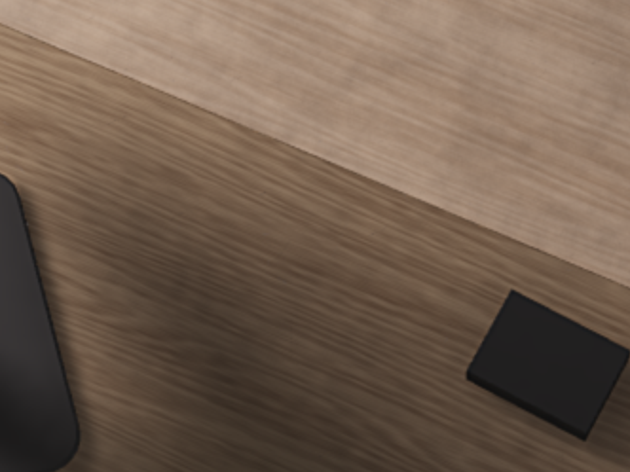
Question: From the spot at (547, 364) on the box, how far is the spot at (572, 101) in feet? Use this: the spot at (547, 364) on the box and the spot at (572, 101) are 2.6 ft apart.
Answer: 2.6 ft

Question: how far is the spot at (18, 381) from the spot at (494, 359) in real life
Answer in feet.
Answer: 1.1 ft

